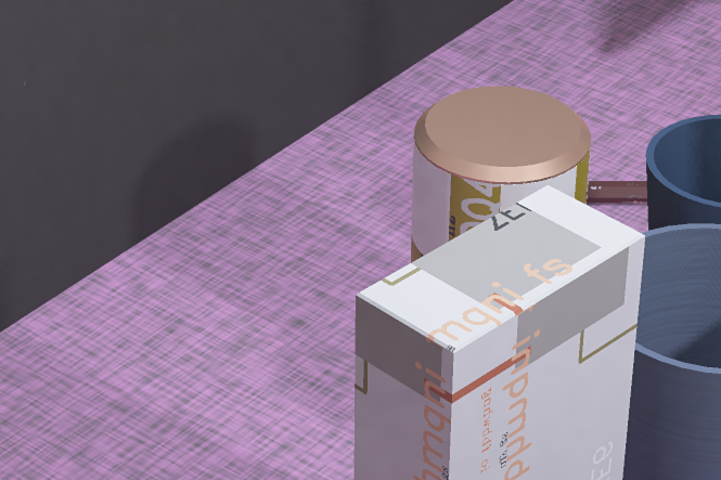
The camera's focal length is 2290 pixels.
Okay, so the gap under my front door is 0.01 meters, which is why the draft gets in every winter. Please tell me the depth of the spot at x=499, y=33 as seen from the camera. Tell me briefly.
Estimated at 1.164 meters.
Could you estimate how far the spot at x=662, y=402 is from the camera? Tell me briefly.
Maybe 0.781 meters.
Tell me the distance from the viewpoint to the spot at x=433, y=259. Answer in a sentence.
It's about 0.69 meters away.
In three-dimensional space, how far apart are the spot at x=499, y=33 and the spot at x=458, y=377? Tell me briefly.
roughly 0.526 meters
